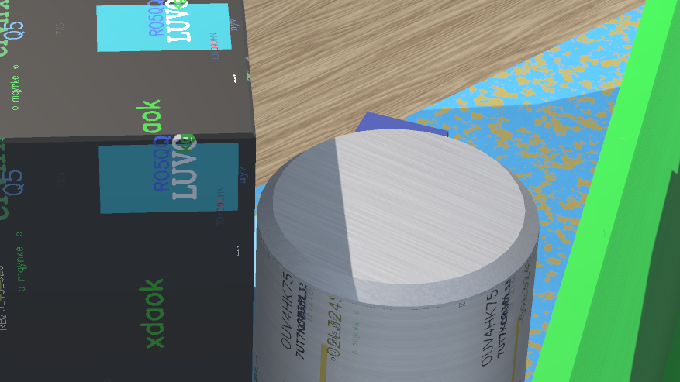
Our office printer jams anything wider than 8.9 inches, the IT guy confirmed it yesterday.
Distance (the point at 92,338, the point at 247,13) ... 62 inches
